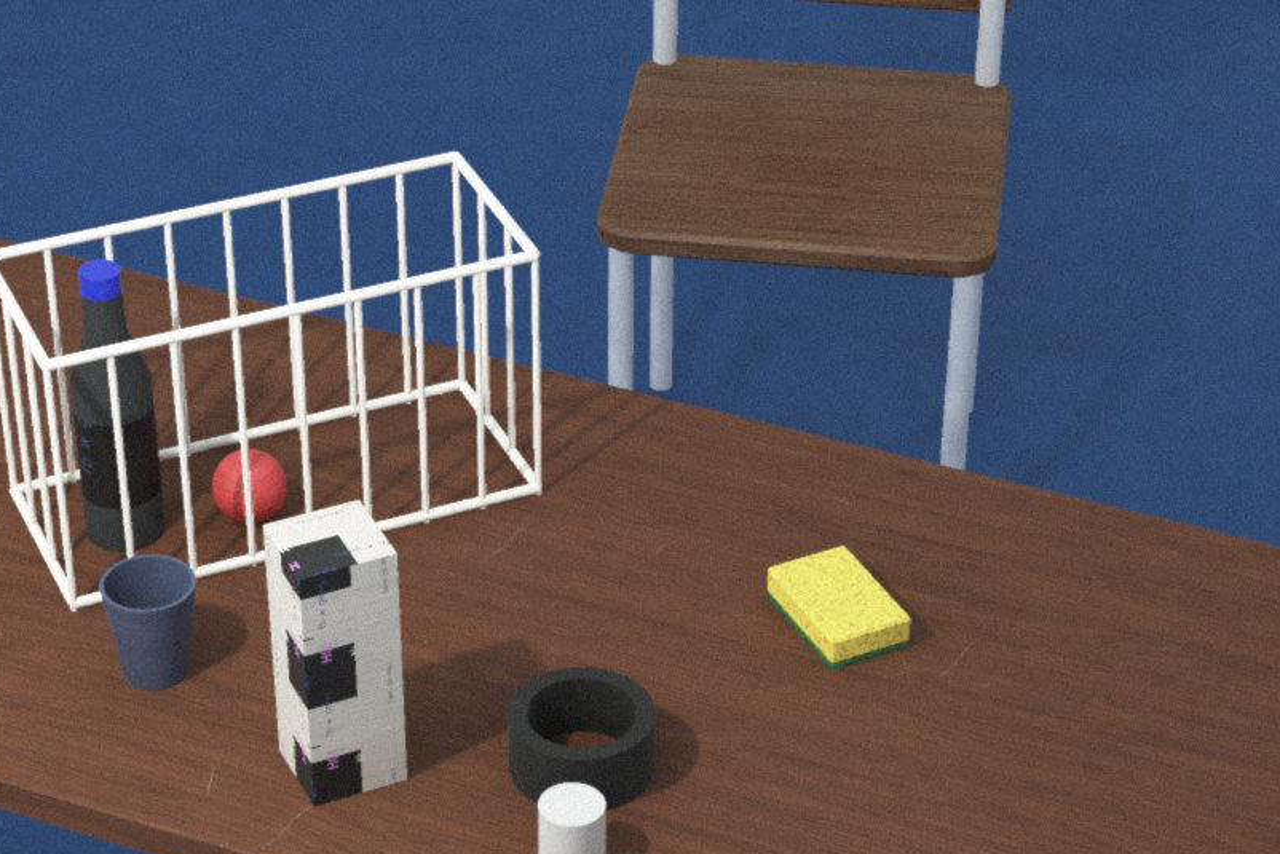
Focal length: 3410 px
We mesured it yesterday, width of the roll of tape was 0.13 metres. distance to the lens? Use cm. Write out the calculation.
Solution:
Physical size = 13.0 cm (given)
Edge pixels: (509, 739), (655, 739)
Size in pixels = 655 - 509 = 146 px
Distance from the camera = focal length · physical size / size in pixels = 3410 · 13.0 / 146 = 303.6 cm
